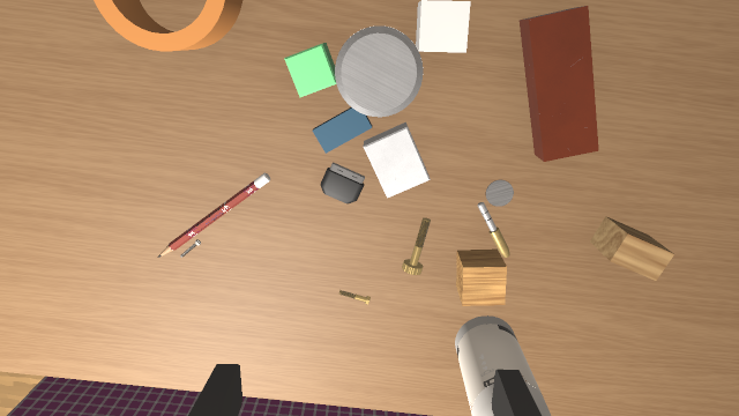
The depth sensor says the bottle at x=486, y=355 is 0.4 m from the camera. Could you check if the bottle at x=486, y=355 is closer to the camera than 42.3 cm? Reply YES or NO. YES
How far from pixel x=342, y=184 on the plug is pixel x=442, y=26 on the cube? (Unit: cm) approx. 14.2 cm
